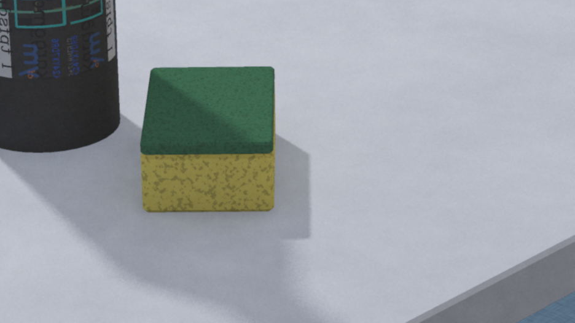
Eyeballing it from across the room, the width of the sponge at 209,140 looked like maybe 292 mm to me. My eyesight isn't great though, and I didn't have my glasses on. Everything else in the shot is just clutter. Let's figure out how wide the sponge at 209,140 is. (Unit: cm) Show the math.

Depth ~ 117.5 cm
Edge pixels: (140, 139), (274, 138)
Apparent span = sqrt((274 - 140)**2 + (139 - 138)**2) = 134 px
Focal length ~ 2510 px
Real span = depth * apparent span / focal length = 117.5 * 134 / 2510 = 6.3 cm
